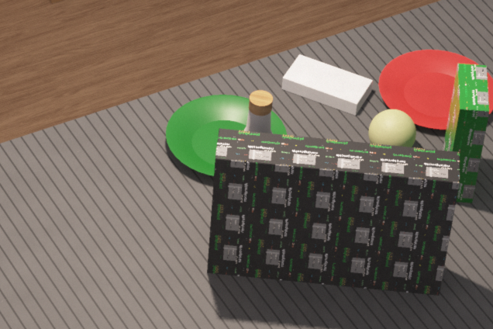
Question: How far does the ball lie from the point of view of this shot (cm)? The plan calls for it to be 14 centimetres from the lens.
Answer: 301 centimetres

